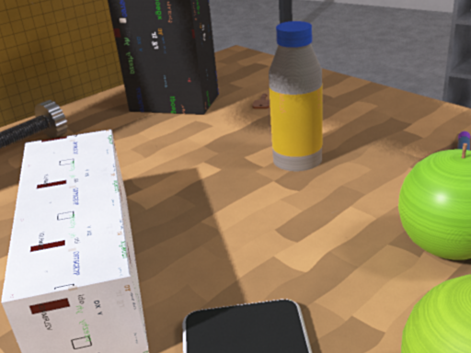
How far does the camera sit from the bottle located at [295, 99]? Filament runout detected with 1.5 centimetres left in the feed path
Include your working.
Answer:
Real span ≈ 12.9 cm
Edges: (295, 21), (295, 170)
Span in the image = 170 - 21 = 149 px
Focal length ≈ 600 px
Distance = focal length × real span / span in the image = 600 × 12.9 / 149 = 51.9 cm
